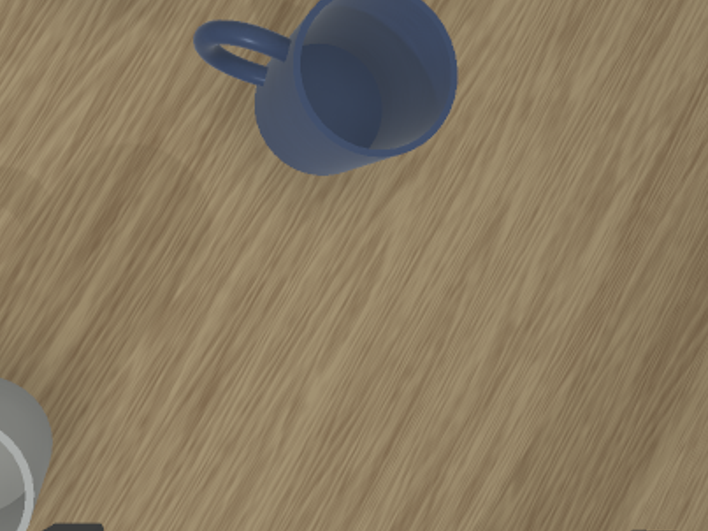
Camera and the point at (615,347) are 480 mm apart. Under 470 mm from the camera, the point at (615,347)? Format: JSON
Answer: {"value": false}
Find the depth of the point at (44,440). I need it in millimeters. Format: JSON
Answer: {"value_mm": 362}
